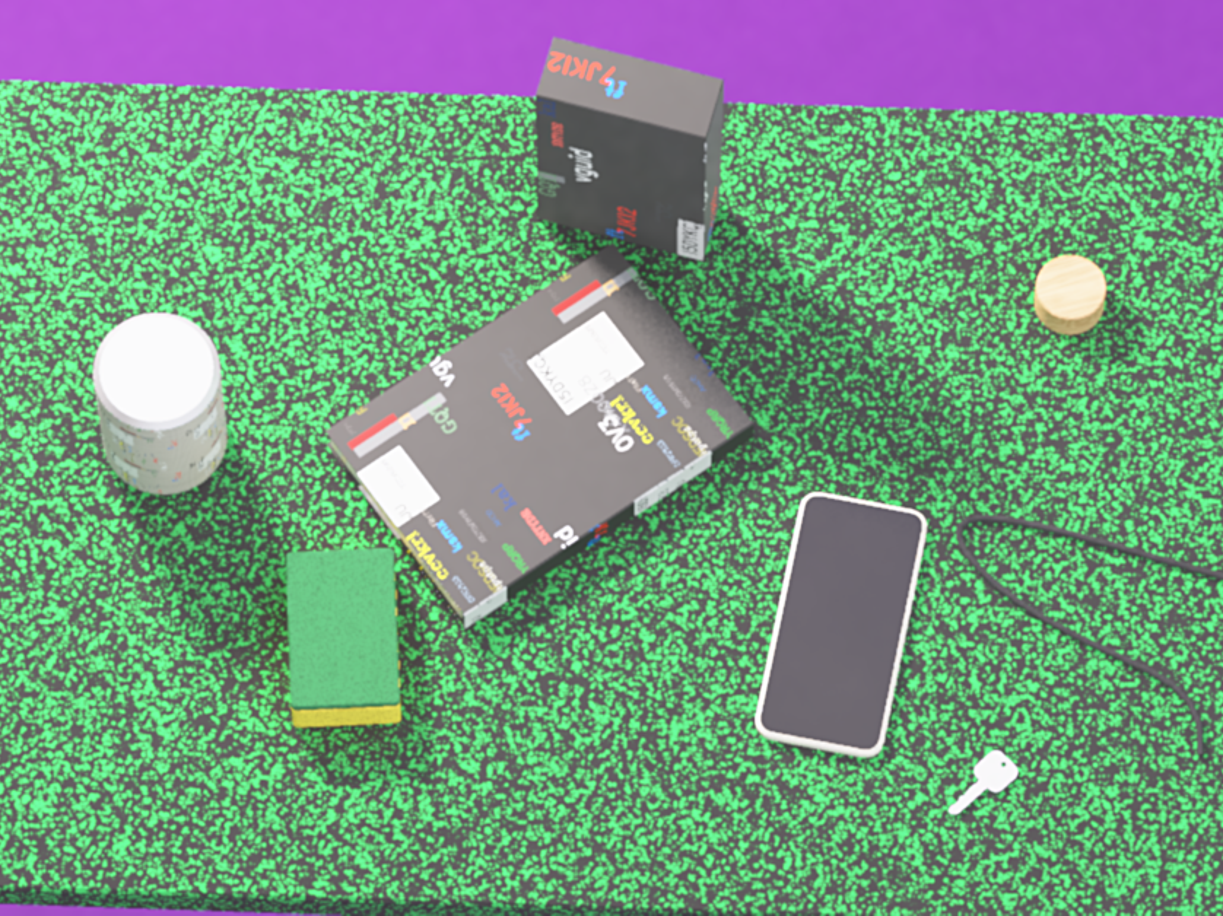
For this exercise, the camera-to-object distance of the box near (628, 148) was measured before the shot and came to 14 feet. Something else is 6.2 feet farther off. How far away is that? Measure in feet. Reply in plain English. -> That would be 20.2 feet.
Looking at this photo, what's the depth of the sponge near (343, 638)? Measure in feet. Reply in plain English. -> 14 feet from the camera.
